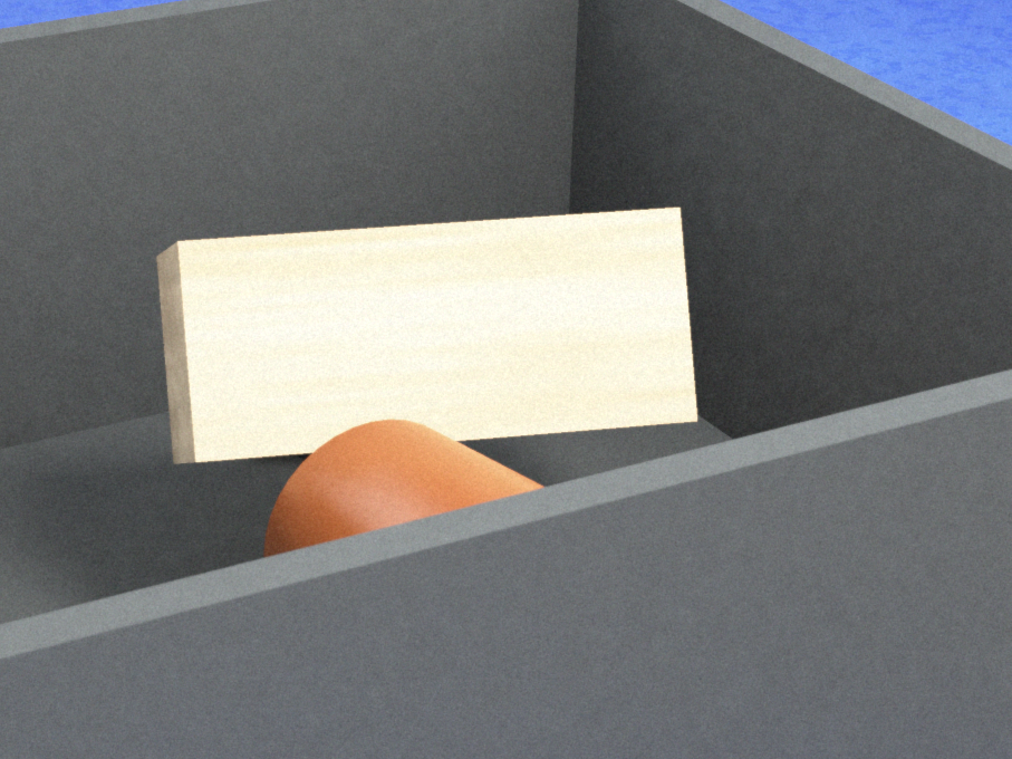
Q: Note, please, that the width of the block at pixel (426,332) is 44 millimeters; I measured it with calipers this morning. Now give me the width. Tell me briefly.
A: The answer is 44 millimeters.
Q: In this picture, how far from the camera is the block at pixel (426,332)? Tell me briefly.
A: 658 millimeters.
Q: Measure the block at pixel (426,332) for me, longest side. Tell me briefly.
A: It's 117 millimeters long.
